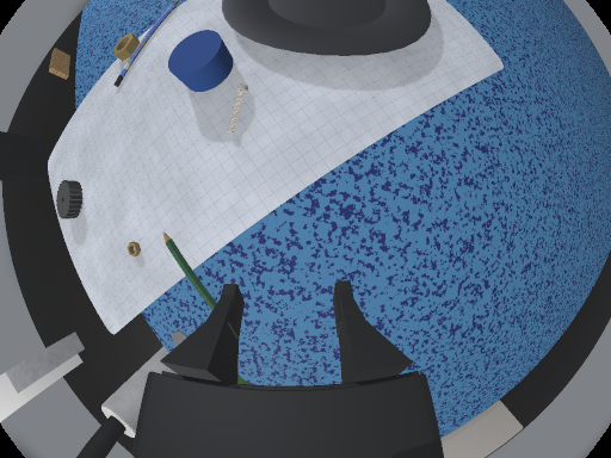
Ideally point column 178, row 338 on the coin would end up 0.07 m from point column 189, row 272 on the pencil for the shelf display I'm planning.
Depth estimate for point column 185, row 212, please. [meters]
0.17 m.
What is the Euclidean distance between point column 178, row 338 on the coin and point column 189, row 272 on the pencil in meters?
Roughly 0.08 m.
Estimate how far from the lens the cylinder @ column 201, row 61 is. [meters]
About 0.13 m from the camera.
